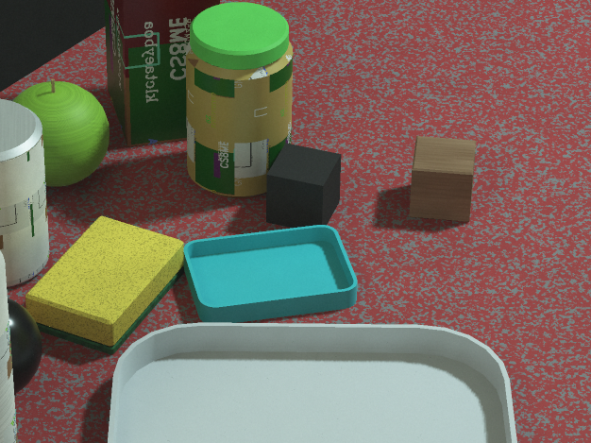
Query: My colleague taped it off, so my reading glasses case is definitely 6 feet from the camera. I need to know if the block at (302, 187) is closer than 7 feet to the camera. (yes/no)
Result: yes
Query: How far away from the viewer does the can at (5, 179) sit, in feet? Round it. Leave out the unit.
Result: 5
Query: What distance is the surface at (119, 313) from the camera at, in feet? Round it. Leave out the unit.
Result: 5
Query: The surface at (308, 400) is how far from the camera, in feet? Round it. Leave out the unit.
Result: 5
